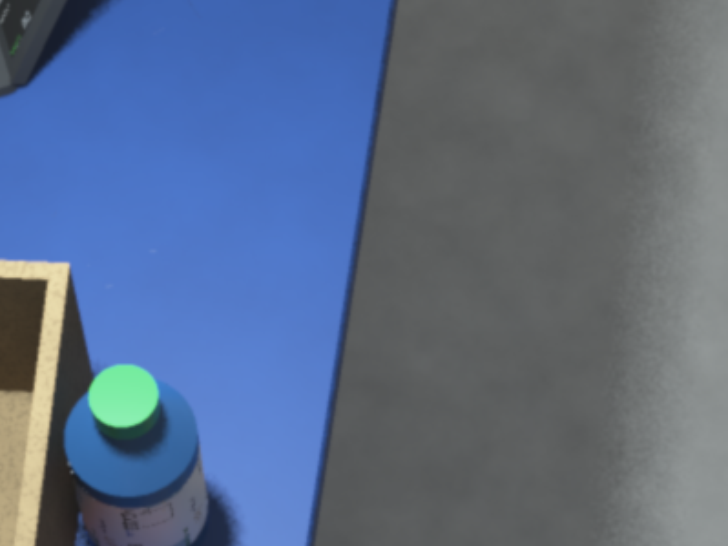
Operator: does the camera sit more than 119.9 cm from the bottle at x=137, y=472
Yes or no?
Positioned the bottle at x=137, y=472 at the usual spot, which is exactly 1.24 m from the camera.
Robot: Yes
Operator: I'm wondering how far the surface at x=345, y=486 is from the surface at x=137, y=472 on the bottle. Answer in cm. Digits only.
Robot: 116.1
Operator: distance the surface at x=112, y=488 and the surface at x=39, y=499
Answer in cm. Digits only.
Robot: 4.5
